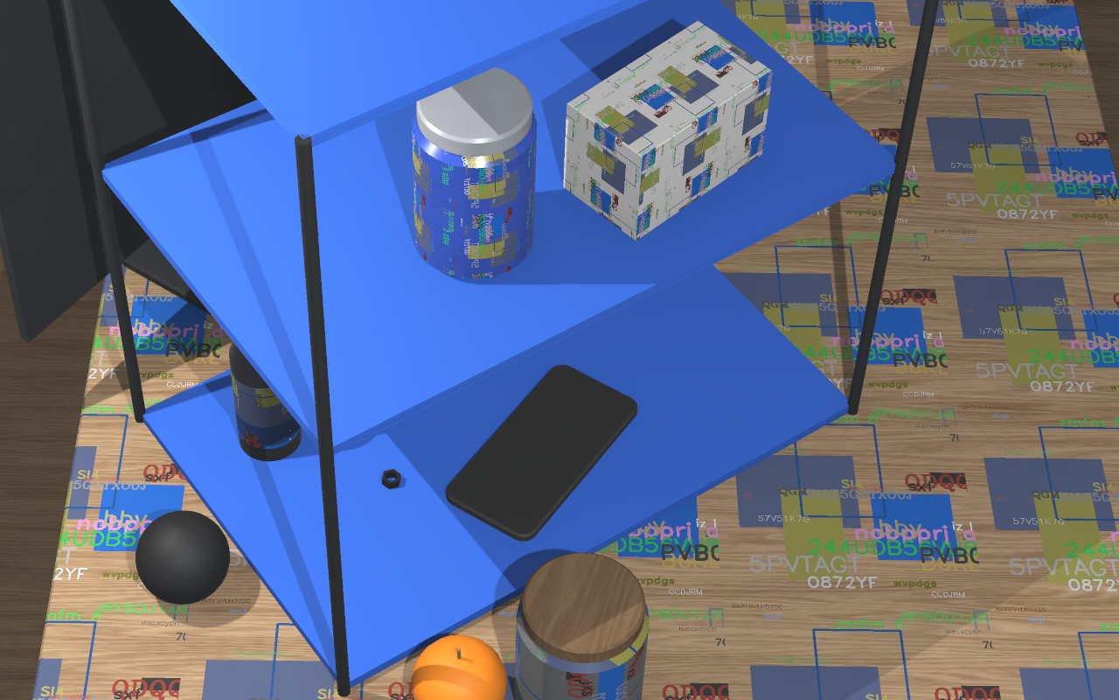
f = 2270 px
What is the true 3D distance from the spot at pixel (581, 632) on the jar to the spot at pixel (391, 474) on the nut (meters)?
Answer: Approximately 0.27 meters.
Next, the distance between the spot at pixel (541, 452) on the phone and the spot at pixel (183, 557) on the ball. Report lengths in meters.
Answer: Approximately 0.29 meters.
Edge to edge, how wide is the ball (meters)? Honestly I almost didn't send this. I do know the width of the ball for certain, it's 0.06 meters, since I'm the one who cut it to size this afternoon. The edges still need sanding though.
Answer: 0.06 meters.
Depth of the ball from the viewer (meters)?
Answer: Approximately 1.46 meters.
